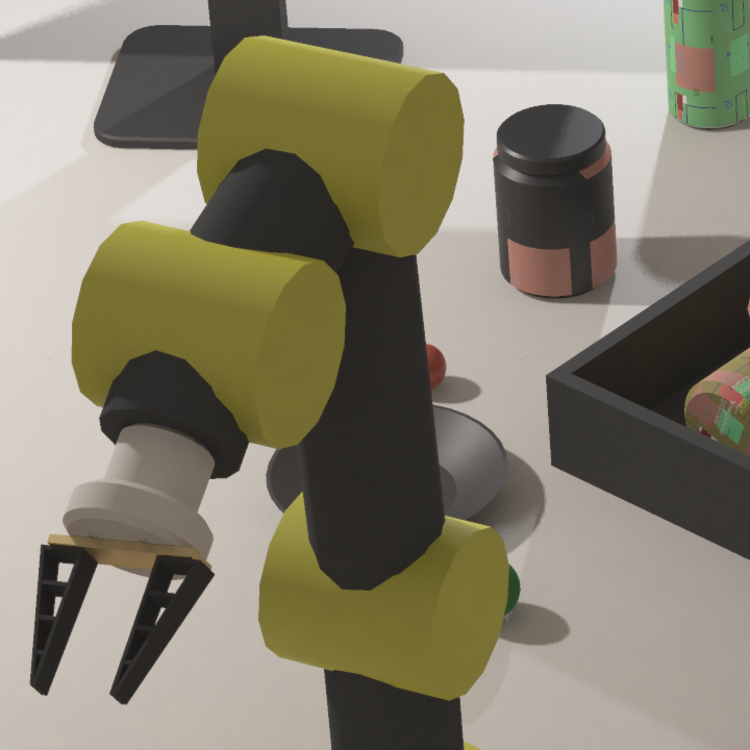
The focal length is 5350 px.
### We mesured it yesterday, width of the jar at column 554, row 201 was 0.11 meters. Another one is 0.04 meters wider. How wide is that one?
0.15 meters.

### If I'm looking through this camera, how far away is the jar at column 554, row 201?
4.97 meters.

